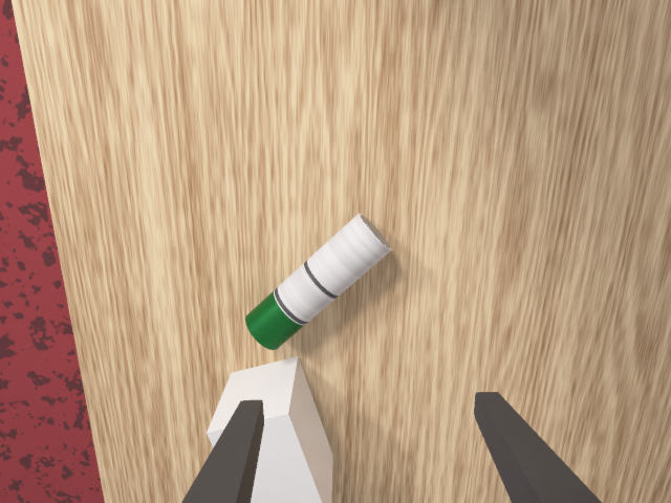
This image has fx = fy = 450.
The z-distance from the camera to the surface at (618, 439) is 236 mm.
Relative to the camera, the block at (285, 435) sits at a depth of 184 mm.
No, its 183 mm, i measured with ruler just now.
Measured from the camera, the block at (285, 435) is 183 mm away.
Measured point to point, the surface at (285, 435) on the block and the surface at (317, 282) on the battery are 64 mm apart.
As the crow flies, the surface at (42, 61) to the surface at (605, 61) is 225 mm.
